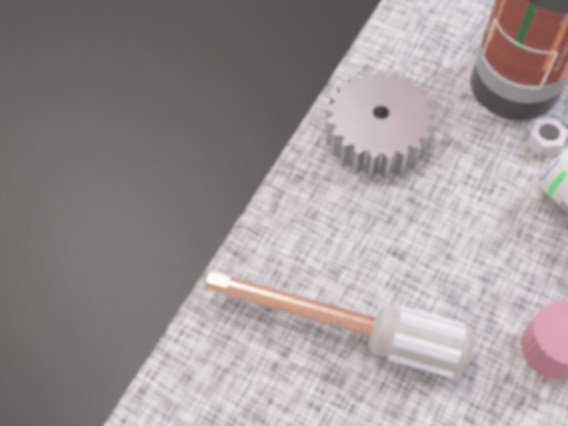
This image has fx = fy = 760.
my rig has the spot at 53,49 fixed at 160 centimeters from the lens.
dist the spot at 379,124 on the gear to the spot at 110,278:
103.8 centimeters
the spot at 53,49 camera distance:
160 centimeters
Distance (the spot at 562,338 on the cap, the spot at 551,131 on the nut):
12.1 centimeters
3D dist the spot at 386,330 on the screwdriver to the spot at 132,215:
113 centimeters
